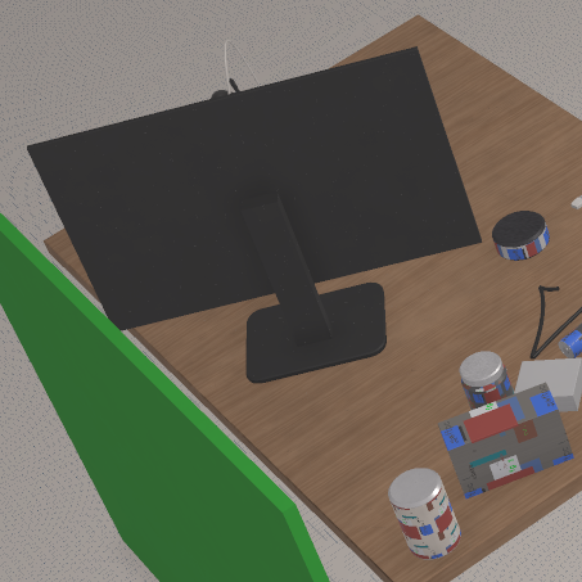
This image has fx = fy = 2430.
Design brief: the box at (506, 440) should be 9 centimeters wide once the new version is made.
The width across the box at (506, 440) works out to 11 centimeters.
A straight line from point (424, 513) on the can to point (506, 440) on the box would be 17 centimeters long.
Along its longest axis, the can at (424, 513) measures 12 centimeters.
